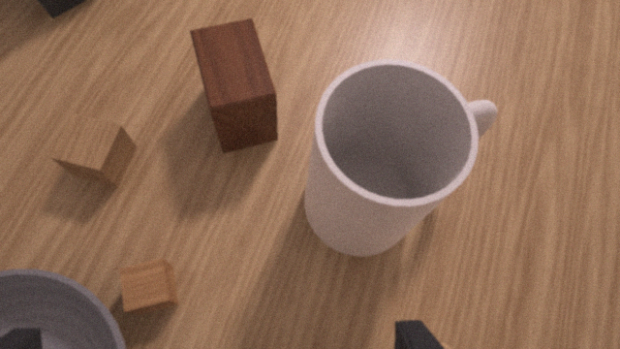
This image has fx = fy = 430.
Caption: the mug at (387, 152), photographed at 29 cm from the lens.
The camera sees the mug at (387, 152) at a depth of 29 cm.
